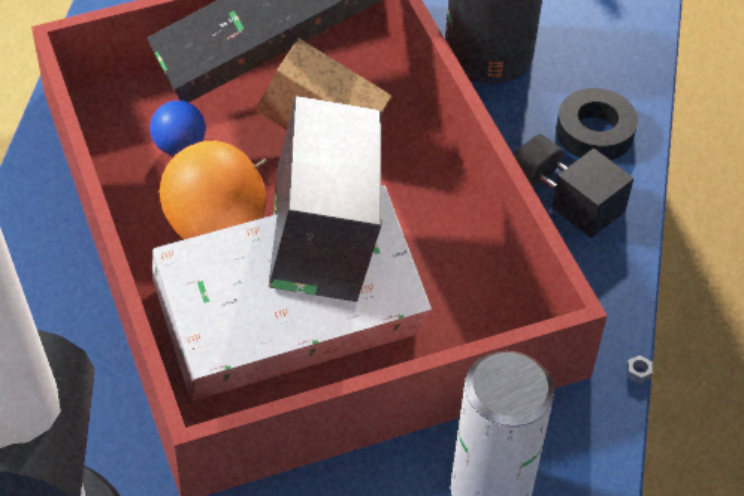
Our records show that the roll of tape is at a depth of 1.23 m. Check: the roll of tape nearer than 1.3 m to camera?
Yes.
